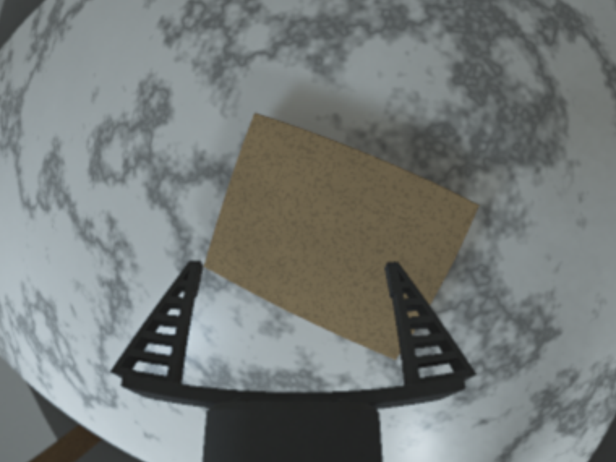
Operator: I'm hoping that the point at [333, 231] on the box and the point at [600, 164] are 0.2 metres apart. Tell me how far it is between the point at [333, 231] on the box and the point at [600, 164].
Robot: Roughly 0.23 metres
